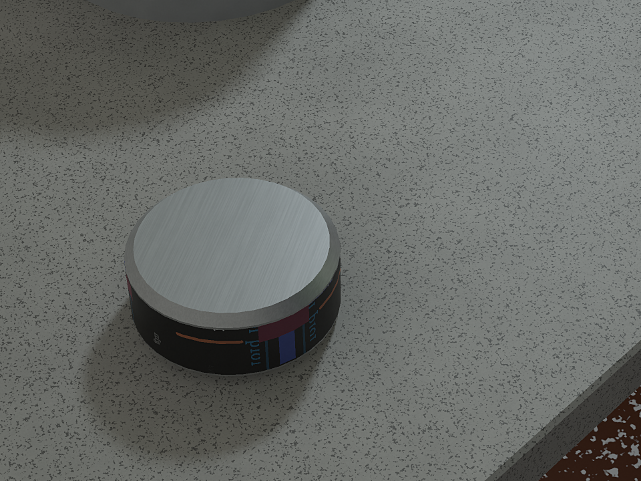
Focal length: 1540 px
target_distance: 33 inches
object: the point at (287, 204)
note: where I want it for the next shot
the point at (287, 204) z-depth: 24.4 inches
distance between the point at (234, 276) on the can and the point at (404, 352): 2.9 inches
